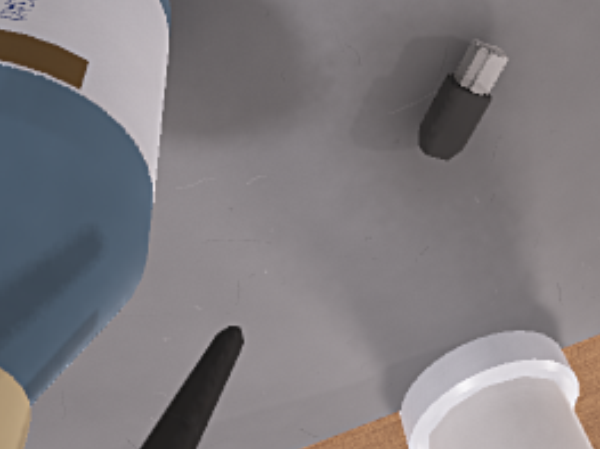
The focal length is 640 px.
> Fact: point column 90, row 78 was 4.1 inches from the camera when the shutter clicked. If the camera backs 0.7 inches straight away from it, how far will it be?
4.8 inches.
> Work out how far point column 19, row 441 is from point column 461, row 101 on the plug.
5.4 inches.
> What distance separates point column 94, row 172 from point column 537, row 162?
6.4 inches.
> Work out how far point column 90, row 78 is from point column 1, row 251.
1.3 inches.
